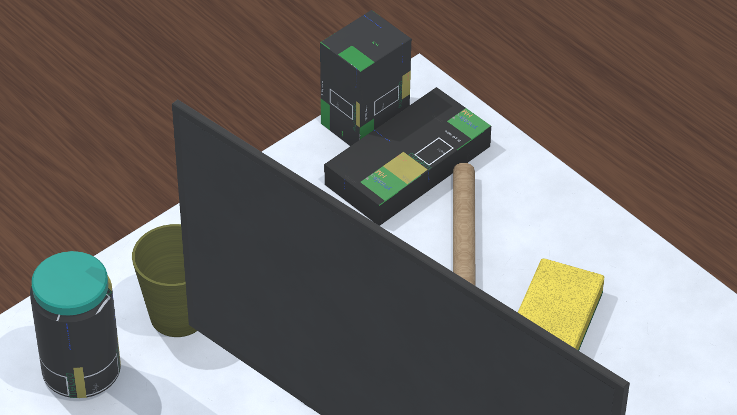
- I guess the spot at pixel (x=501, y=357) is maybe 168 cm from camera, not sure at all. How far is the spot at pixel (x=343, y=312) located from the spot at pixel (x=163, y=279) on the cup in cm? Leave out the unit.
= 43
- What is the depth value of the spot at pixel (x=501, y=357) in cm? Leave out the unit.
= 204
